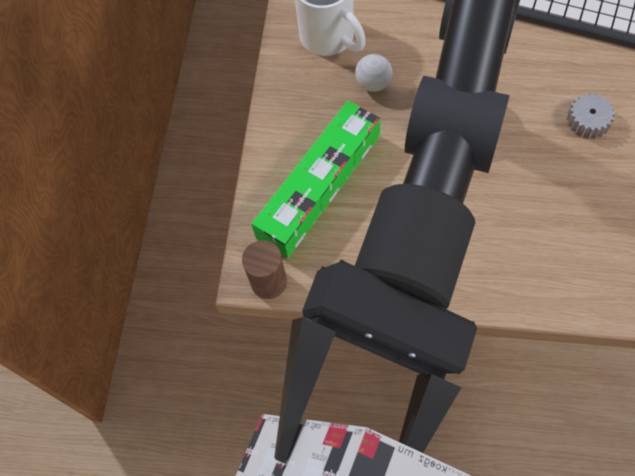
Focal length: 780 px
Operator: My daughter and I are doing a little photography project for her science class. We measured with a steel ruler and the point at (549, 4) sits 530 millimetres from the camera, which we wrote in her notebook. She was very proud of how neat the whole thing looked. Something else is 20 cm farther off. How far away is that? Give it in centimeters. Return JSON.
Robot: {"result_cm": 73}
